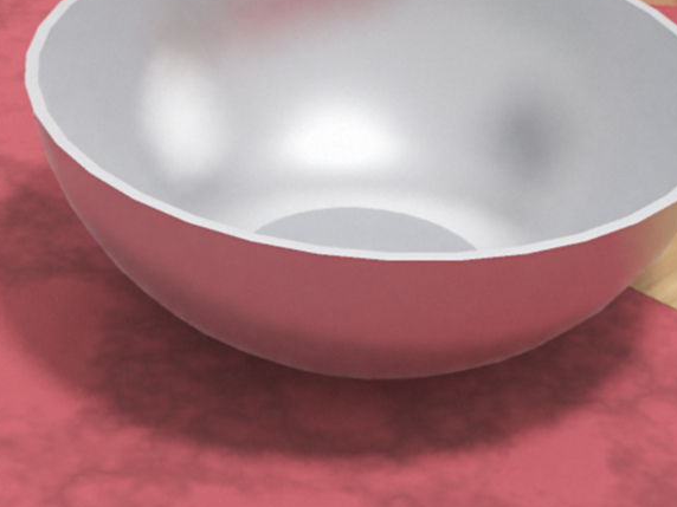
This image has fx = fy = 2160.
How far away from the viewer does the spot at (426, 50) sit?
61.8 centimetres
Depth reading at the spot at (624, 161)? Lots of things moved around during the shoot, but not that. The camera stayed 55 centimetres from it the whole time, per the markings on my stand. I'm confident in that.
55 centimetres
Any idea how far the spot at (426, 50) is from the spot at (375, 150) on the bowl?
3.1 centimetres
